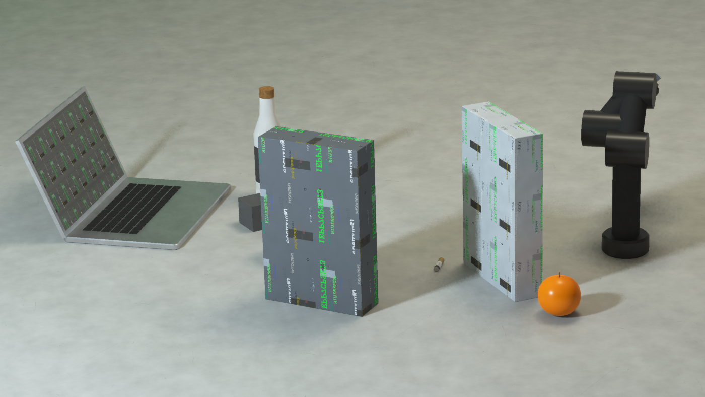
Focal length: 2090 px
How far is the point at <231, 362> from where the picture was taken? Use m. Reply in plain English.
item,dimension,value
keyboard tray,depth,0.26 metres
Estimated at 3.49 metres.
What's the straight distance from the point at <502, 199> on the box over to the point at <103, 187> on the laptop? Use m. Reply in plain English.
Around 0.94 metres, point to point.
